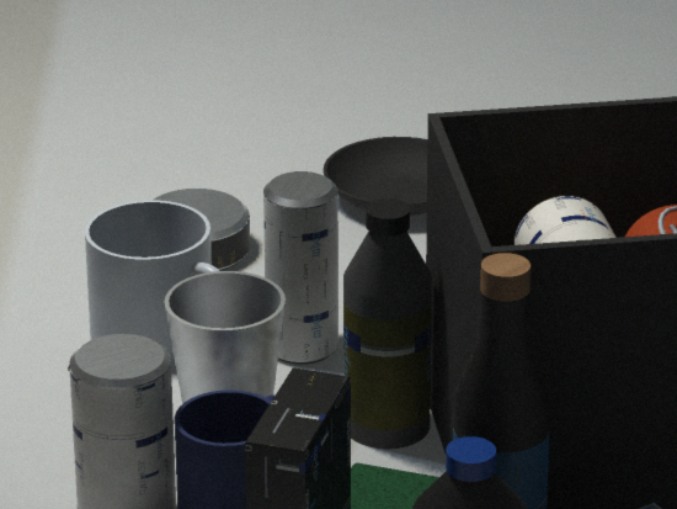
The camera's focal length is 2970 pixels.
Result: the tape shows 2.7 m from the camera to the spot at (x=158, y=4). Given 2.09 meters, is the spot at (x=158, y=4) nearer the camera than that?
No
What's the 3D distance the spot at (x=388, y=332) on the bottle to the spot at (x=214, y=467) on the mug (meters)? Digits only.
0.17
